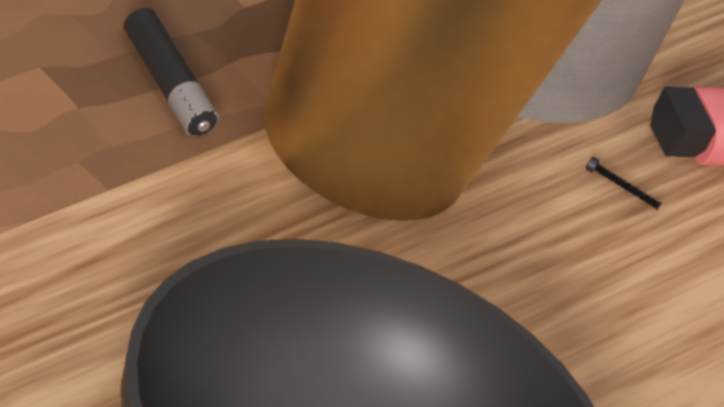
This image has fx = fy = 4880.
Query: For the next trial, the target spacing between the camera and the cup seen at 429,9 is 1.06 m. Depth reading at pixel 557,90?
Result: around 1.47 m
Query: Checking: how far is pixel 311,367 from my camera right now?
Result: around 1.33 m
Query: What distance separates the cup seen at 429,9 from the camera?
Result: around 1.35 m
